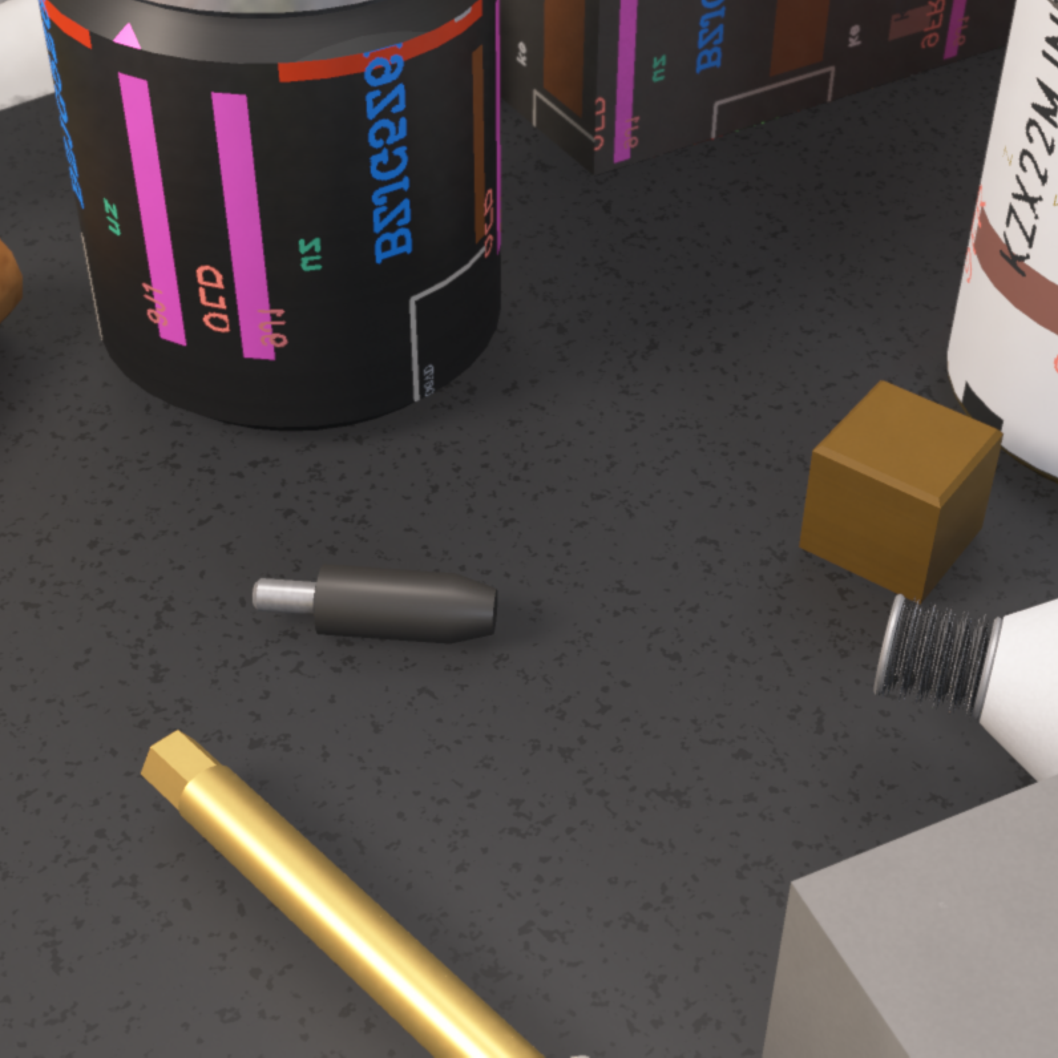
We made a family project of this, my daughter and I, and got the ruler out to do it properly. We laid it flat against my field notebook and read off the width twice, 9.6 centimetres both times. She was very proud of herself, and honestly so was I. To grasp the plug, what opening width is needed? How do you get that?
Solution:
Depth ≈ 30.3 cm
Opposite edges: (372, 637), (377, 568)
Size in pixels = √((377 − 372)² + (637 − 568)²) = 69 px
Focal length ≈ 1850 px
True size = depth × size in pixels / focal length = 30.3 × 69 / 1850 = 1.1 cm
